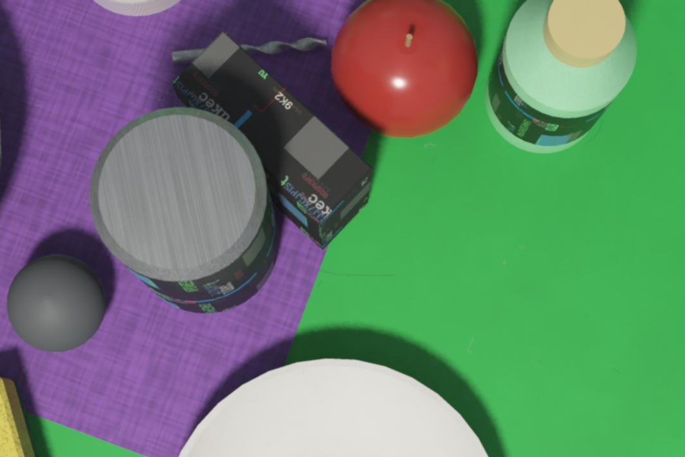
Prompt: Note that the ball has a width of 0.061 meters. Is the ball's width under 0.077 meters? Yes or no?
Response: yes

